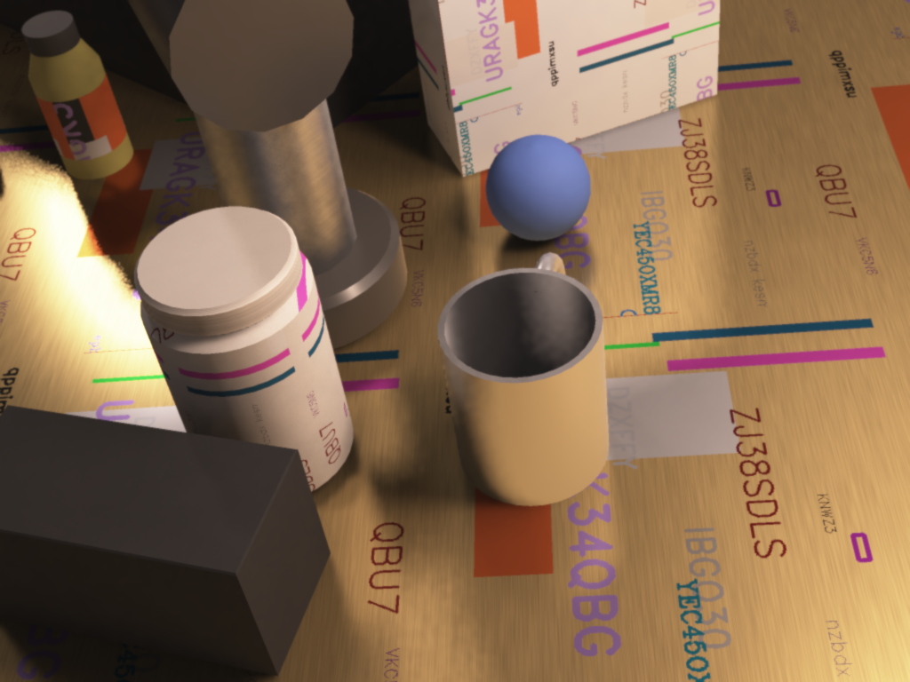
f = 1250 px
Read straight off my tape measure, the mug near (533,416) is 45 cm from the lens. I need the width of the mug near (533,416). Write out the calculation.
Distance from the camera = 45.0 cm (from the question)
Edges: (449, 396), (604, 368)
Size in the image = sqrt((604 - 449)^2 + (396 - 368)^2) = 158 px
Actual size = distance from the camera * size in the image / focal length = 45.0 * 158 / 1250 = 5.7 cm
